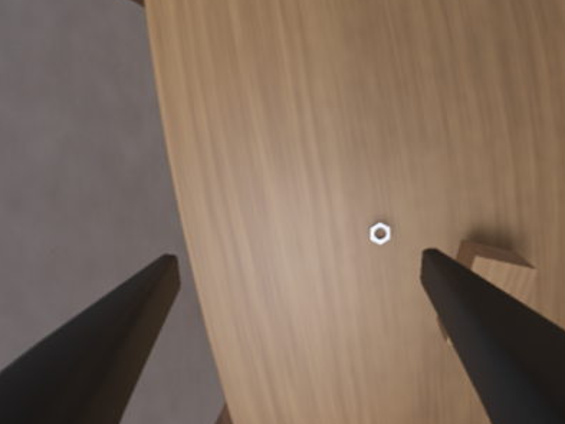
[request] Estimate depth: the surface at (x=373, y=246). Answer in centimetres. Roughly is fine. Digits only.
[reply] 31
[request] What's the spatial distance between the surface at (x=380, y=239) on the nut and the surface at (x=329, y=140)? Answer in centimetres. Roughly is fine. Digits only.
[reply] 8
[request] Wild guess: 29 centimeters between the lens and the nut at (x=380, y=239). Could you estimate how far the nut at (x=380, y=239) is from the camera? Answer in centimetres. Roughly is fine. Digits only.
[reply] 31
